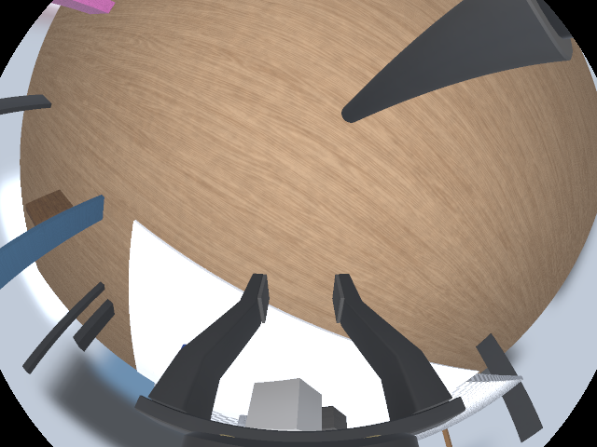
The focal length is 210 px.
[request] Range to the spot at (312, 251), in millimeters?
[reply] 1147mm
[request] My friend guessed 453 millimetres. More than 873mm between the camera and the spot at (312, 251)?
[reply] Yes
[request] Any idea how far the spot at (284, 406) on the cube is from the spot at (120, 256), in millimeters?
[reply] 1900mm
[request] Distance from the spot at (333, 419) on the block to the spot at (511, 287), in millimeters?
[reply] 2424mm
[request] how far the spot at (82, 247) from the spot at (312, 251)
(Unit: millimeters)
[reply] 2372mm
